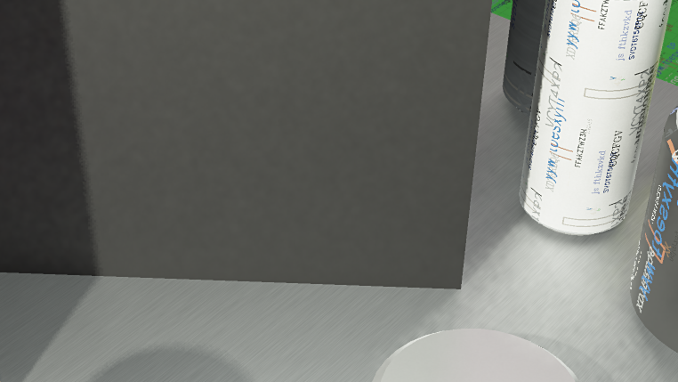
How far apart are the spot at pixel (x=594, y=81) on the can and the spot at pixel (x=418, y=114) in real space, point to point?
3.4 in

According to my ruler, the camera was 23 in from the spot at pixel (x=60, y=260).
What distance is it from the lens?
23 in

